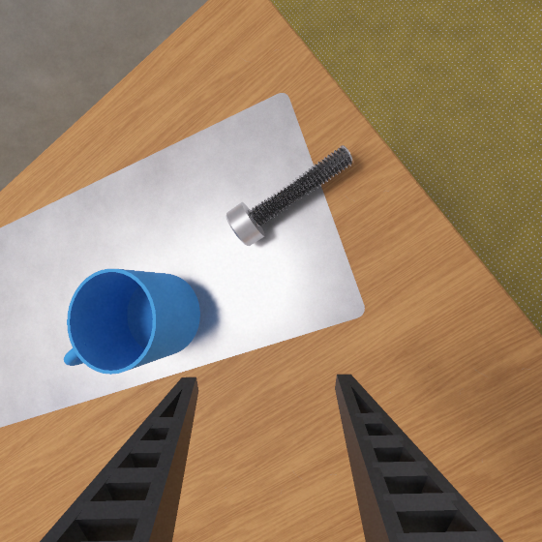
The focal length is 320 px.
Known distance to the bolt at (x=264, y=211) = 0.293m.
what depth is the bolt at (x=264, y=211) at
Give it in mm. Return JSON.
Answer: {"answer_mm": 293}
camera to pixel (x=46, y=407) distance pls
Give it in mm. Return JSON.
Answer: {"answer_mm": 370}
